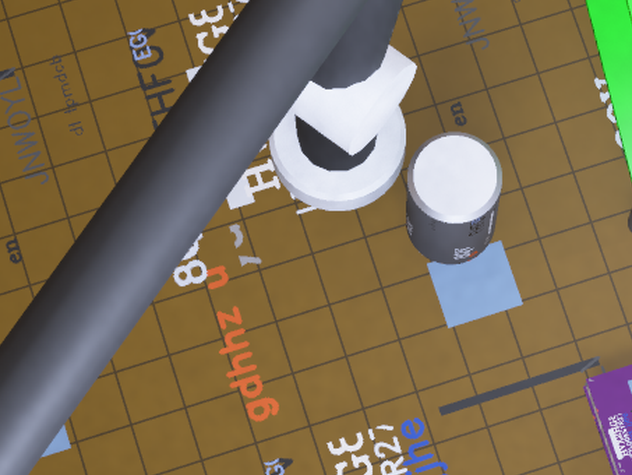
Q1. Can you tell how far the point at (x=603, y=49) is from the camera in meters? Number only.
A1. 1.91

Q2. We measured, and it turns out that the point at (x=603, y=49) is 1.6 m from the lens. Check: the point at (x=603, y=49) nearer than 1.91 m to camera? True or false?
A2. True.

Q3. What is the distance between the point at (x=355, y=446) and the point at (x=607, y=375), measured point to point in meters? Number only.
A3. 0.16

